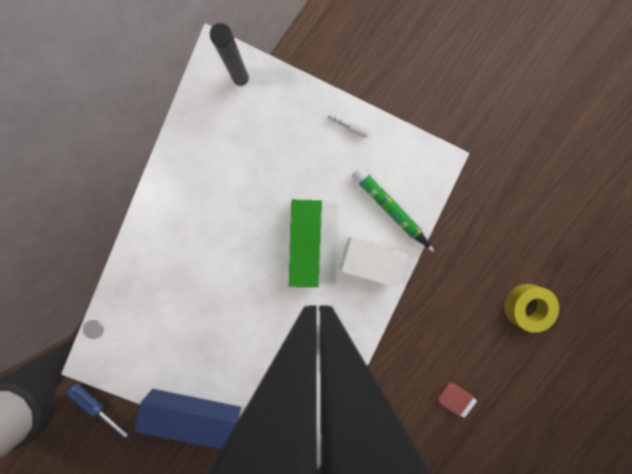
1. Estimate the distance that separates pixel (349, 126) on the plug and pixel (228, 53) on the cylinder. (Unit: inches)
~6.1 in
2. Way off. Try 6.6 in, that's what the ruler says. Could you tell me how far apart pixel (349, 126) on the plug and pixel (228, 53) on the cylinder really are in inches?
6.6 in
